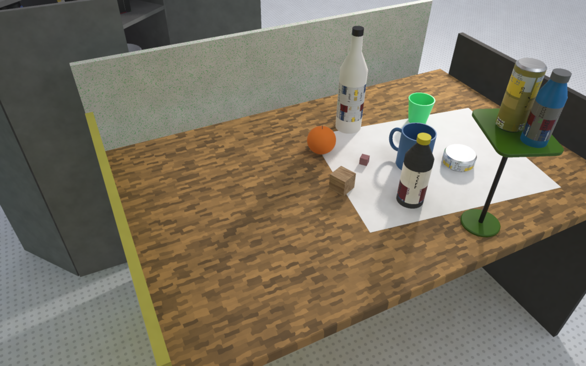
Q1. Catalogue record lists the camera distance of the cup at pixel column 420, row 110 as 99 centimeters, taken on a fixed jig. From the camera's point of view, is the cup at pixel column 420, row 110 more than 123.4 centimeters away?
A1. nope

